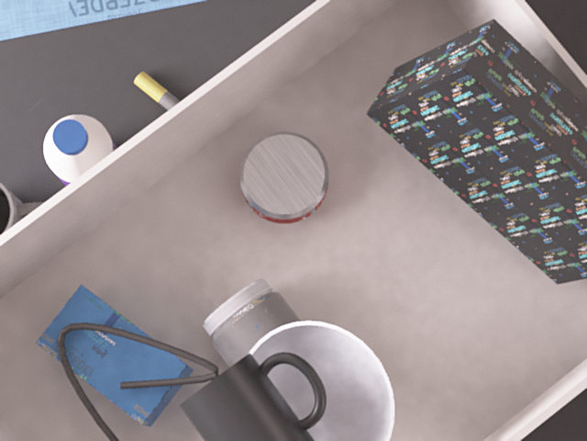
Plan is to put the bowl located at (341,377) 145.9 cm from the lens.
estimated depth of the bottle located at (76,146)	122.1 cm
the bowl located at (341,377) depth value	123.4 cm
